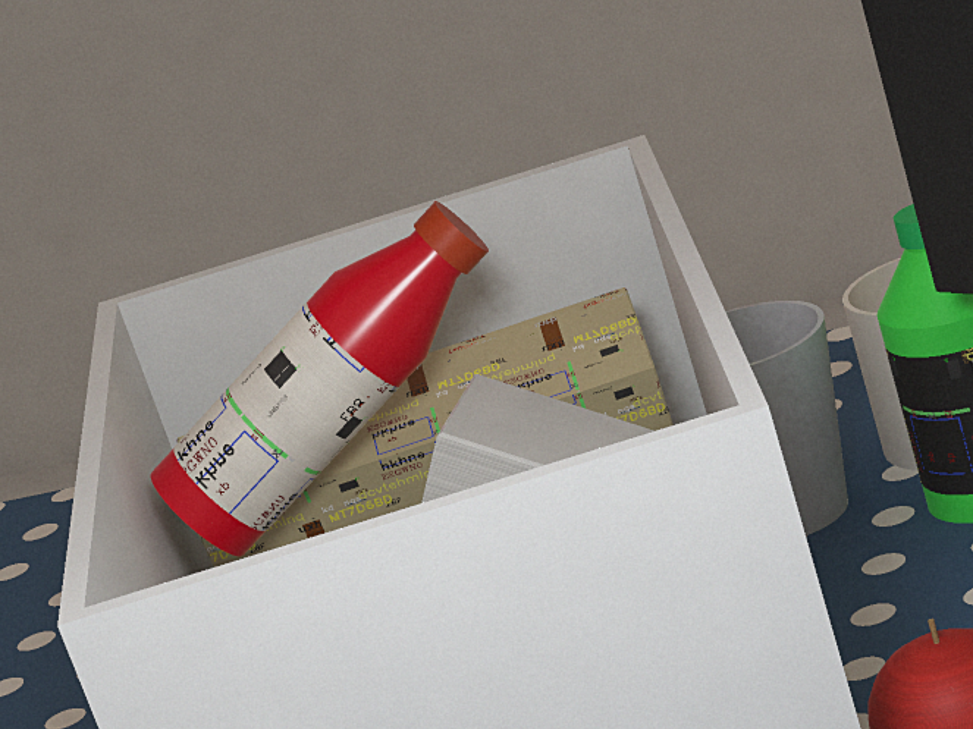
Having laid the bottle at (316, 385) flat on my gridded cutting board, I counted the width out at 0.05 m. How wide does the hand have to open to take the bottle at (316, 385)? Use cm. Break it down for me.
Actual size ≈ 5.0 cm (as stated)
Answer: 5.0 cm
